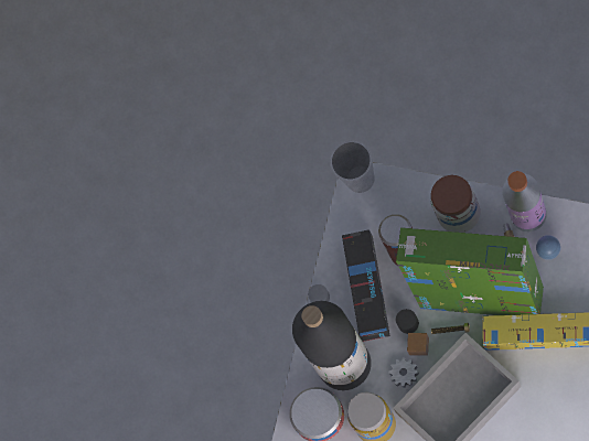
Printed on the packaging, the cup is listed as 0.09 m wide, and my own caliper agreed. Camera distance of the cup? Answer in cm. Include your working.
True size = 9.0 cm, as given
Endpoints: (337, 146), (373, 183)
Apparent size = √((373 − 337)² + (183 − 146)²) = 52 px
Focal length ≈ 2780 px
Depth = focal length × true size ÷ apparent size = 2780 × 9.0 ÷ 52 = 481.2 cm
